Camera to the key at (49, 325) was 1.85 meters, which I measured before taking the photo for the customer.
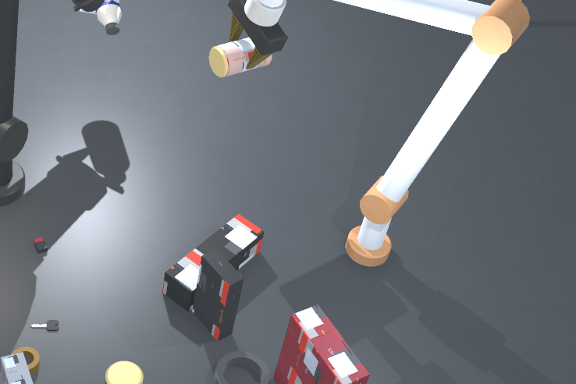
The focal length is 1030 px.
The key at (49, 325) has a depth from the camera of 1.85 meters.
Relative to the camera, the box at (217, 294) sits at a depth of 1.83 meters.
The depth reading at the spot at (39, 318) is 1.86 meters.
